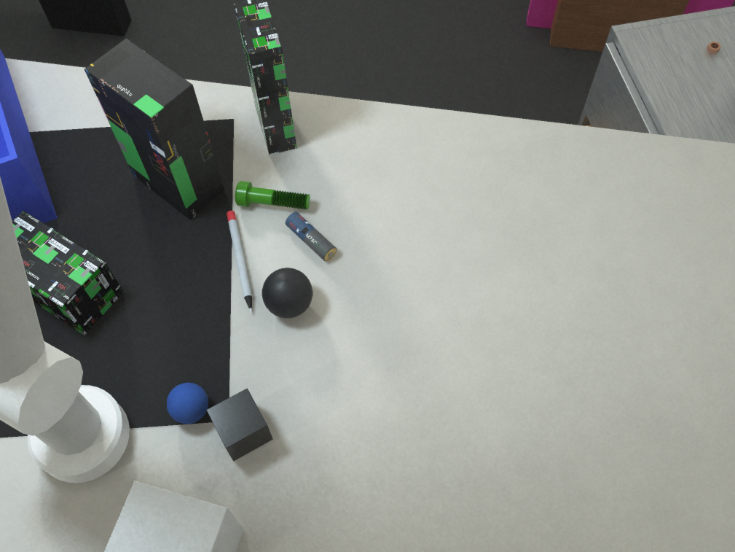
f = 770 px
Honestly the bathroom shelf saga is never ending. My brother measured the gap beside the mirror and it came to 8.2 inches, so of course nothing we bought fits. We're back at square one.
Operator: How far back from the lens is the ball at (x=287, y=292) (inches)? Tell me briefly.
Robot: Depth: 33 inches.
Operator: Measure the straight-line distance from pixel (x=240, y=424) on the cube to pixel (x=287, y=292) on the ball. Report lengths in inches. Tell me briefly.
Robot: Just about 6 inches.
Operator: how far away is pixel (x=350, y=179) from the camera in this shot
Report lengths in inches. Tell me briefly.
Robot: Roughly 38.4 inches.
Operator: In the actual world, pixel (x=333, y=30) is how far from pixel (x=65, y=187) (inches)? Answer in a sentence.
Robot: It comes to 60.5 inches.
